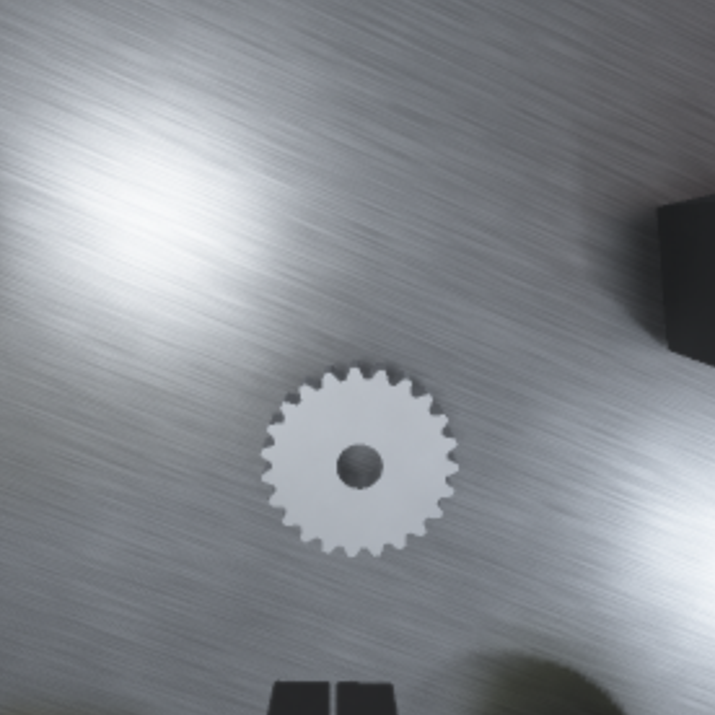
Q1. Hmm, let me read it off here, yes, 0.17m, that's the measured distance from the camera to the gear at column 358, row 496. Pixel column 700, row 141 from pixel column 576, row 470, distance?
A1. I get 0.075m.

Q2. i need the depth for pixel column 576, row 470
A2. Depth: 0.181m.

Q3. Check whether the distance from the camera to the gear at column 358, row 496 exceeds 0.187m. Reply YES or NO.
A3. NO

